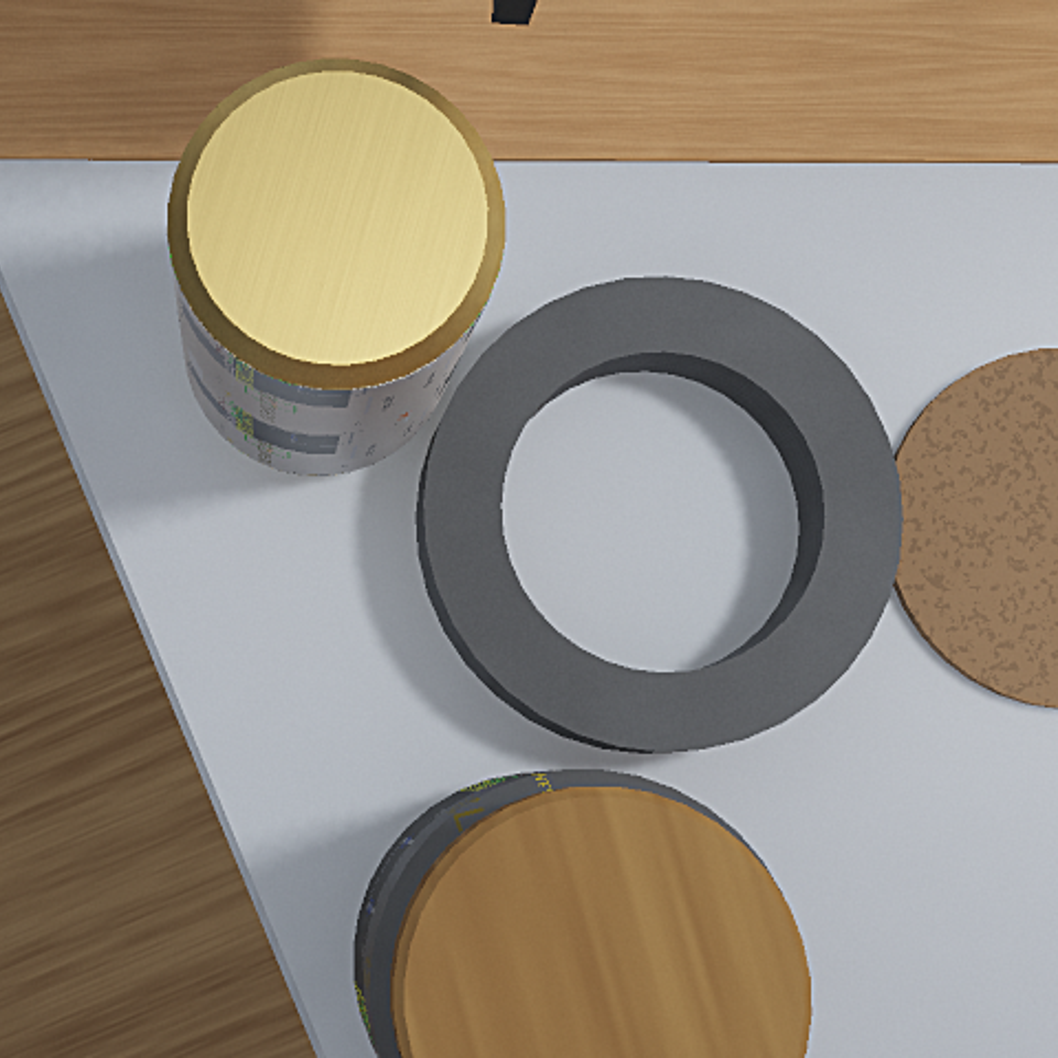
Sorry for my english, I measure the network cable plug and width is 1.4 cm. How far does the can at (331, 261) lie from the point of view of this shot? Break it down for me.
True span: about 6.3 cm
Endpoints: (173, 267), (499, 267)
Span in pixels = 499 - 173 = 326 px
Focal length: about 2160 px
Depth = focal length * true span / span in pixels = 2160 * 6.3 / 326 = 41.7 cm
